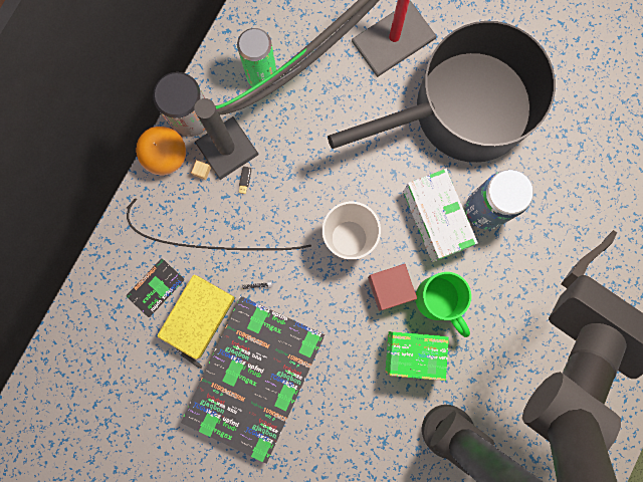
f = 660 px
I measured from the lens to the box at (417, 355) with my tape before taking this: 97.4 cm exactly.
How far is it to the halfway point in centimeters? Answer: 48.7cm
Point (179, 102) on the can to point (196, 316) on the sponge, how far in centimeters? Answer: 32.8cm
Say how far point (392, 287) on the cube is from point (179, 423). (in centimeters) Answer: 39.6cm
